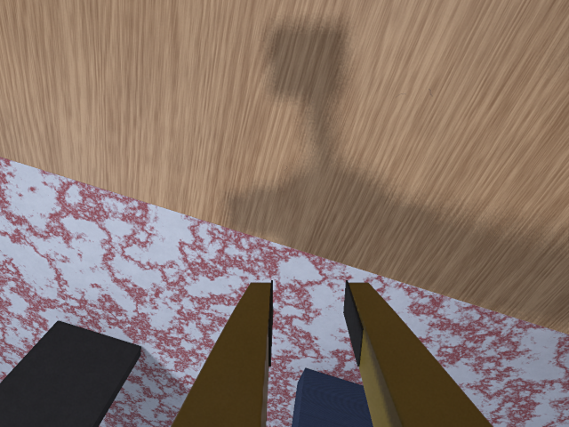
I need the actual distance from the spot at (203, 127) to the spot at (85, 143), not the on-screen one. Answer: 91 mm
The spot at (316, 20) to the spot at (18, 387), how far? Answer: 1864 mm
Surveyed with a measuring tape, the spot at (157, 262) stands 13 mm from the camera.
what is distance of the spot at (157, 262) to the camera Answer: Roughly 1399 mm. The 13 mm figure must have the wrong number or unit.
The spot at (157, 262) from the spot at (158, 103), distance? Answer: 1283 mm
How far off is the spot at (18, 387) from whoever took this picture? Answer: 1429 mm
